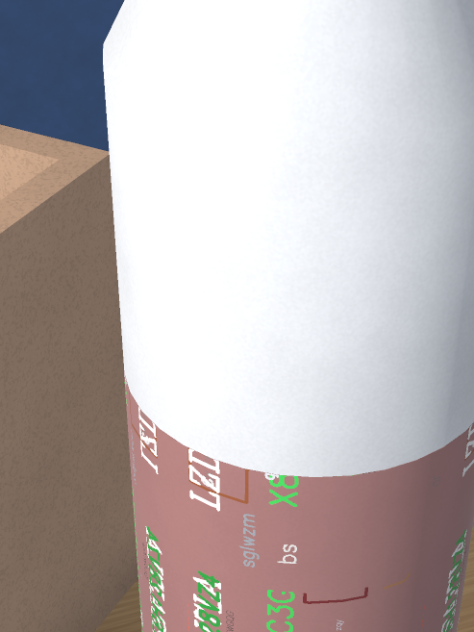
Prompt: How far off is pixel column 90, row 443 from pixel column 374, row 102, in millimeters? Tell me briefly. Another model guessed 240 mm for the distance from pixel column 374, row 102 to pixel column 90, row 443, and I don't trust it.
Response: I'd say 200 mm.

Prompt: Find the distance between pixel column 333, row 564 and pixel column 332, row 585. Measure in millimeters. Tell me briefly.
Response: Roughly 7 mm in a straight line.

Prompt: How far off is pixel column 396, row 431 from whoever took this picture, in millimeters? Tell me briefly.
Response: That's 255 mm.

